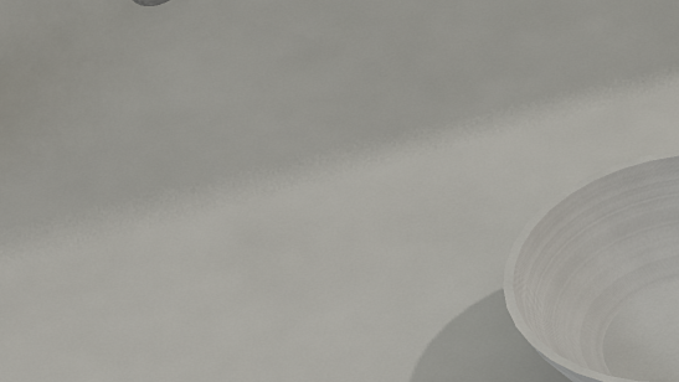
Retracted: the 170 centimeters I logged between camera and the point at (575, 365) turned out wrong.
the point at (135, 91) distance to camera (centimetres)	150
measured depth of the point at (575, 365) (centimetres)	129
